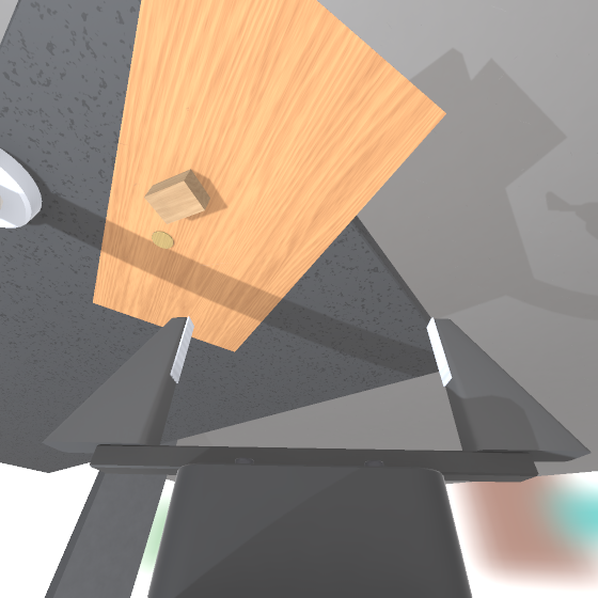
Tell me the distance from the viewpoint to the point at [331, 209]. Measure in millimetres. The camera depth at the point at [331, 209] is 308mm.
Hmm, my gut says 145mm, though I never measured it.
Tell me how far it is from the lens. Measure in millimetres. The point at [331, 209] has a depth from the camera of 308mm.
